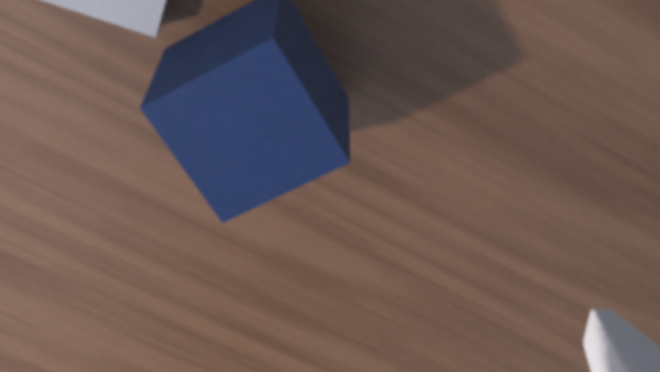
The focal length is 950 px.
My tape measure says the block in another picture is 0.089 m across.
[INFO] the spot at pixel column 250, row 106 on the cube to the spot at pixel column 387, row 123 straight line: 0.058 m
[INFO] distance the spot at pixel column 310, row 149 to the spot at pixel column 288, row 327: 0.097 m
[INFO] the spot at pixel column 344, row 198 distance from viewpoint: 0.29 m
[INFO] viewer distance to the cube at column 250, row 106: 0.232 m
